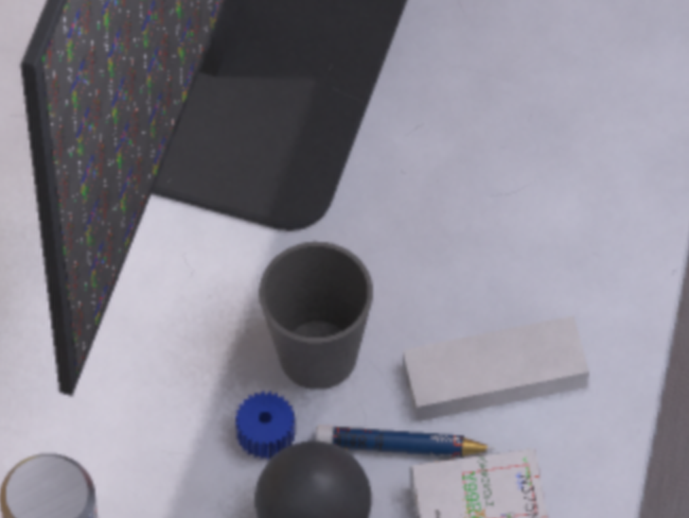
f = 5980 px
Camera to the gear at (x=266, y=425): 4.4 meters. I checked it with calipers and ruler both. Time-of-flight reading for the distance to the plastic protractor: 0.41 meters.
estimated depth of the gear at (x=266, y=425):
4.4 meters.
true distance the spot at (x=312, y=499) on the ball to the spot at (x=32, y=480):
0.22 meters.
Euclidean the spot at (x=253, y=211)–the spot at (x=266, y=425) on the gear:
0.19 meters.
